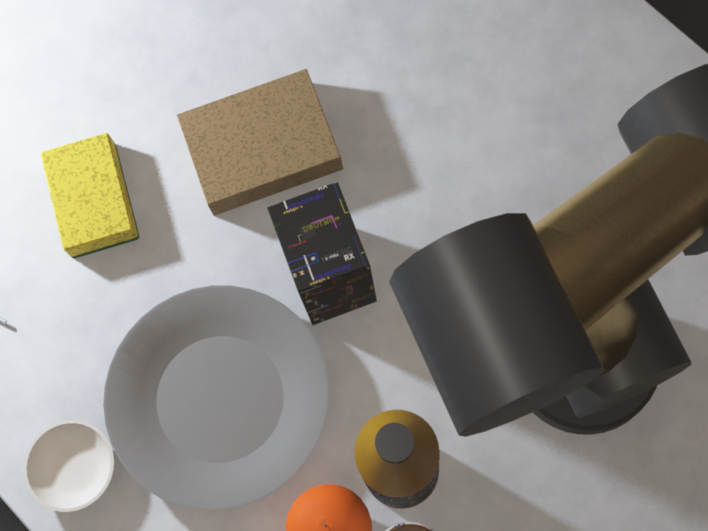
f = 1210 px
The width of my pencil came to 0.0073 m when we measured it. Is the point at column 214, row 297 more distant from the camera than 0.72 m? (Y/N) Y
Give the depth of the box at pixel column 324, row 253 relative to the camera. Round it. Approximately 1.03 m
